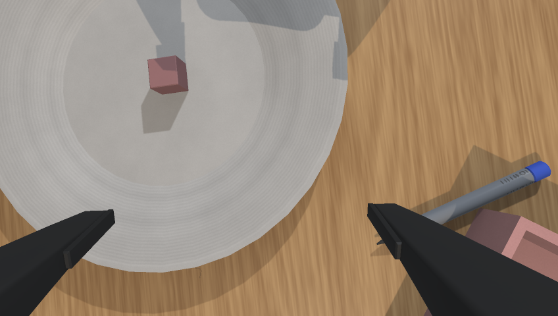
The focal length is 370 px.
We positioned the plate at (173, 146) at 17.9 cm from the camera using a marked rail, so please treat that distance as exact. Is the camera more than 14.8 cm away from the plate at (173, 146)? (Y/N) Y
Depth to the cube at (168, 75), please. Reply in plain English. The depth is 16.7 cm.
